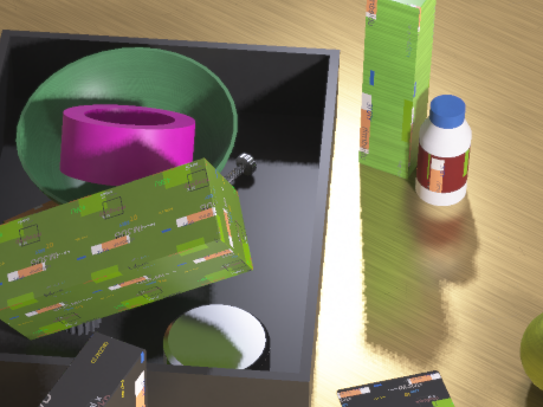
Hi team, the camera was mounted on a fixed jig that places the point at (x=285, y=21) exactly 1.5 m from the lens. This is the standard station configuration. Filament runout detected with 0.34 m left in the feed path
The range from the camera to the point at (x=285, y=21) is 1.5 m.
